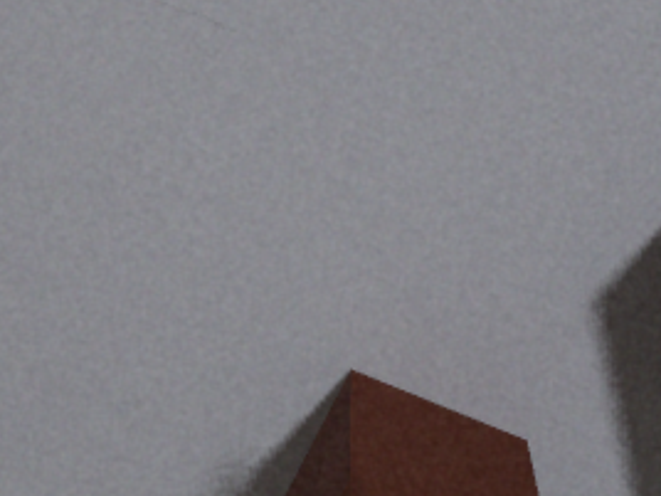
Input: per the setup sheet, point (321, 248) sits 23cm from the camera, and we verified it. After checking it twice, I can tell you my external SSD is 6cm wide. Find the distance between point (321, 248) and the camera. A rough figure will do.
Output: 23cm
